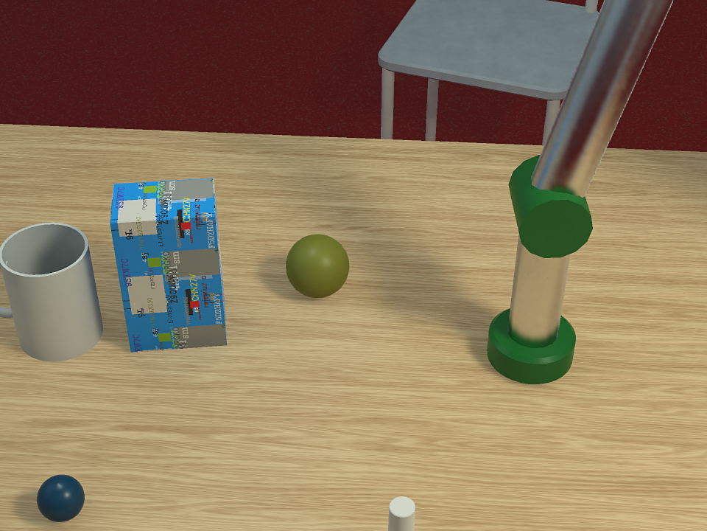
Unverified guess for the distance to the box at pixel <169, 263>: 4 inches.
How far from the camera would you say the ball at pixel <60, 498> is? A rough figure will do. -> The z-distance from the camera to the ball at pixel <60, 498> is 38 inches.
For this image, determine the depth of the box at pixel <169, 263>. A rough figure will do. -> The z-distance from the camera to the box at pixel <169, 263> is 43 inches.
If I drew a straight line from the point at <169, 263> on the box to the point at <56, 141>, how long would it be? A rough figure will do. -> From the point at <169, 263> on the box to the point at <56, 141> it is 17 inches.
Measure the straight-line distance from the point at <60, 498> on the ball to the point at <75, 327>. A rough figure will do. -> The vector from the point at <60, 498> on the ball to the point at <75, 327> has a length of 8 inches.
